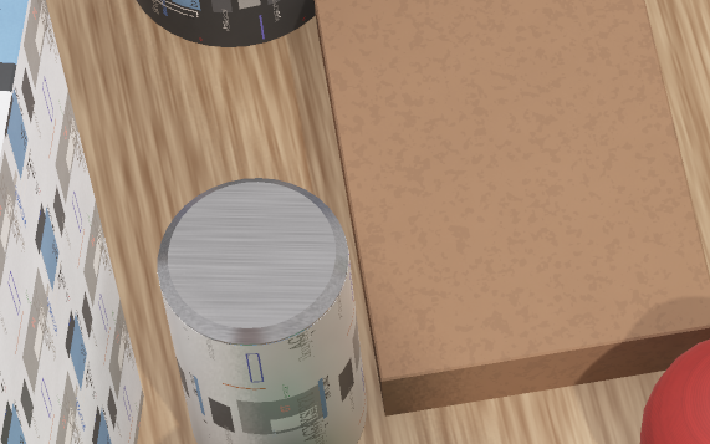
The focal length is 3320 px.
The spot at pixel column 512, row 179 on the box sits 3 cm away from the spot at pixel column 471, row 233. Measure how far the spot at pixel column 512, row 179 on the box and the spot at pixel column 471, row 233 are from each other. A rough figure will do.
3 cm
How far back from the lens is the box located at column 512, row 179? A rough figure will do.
135 cm
